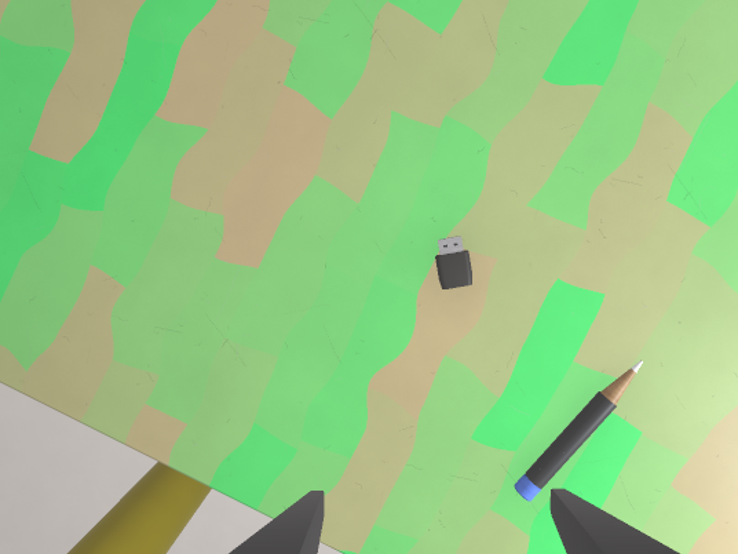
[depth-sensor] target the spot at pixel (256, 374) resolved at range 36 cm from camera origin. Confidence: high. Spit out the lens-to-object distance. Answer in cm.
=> Along the camera's viewing axis, the spot at pixel (256, 374) is 36 cm out.
